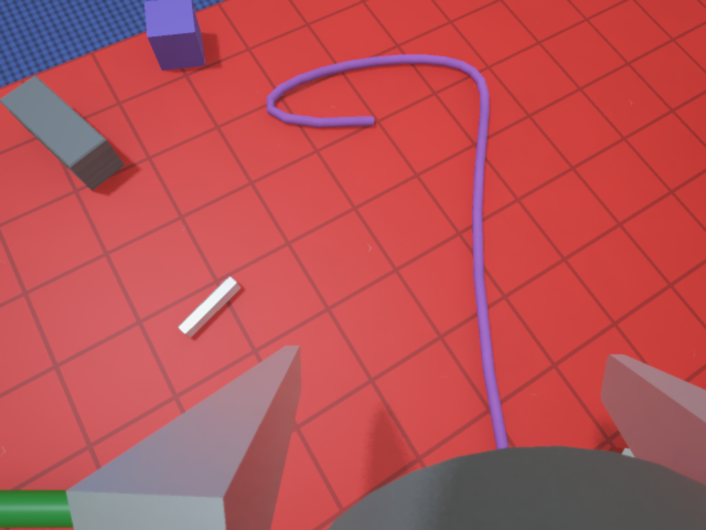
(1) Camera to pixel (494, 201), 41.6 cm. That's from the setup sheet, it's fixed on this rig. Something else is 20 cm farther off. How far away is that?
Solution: 61.6 cm.
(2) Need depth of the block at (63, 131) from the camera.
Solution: Approximately 36.9 cm.
